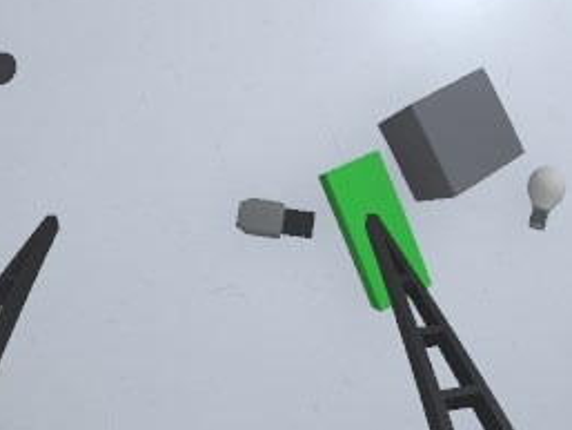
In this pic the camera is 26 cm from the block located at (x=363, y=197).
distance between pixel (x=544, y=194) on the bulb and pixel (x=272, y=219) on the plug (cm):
17
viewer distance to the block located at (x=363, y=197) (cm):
26
